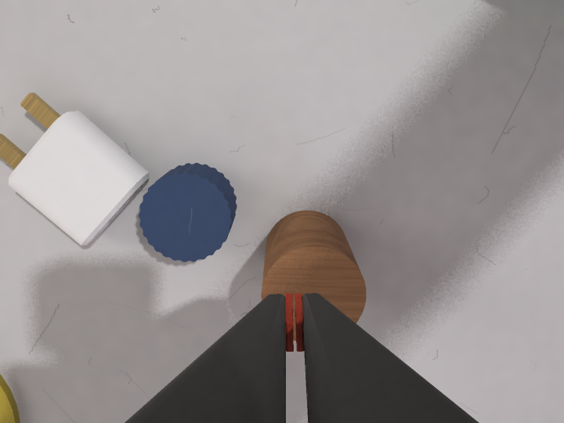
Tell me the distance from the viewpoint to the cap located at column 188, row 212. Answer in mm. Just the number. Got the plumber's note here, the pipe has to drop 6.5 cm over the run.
189

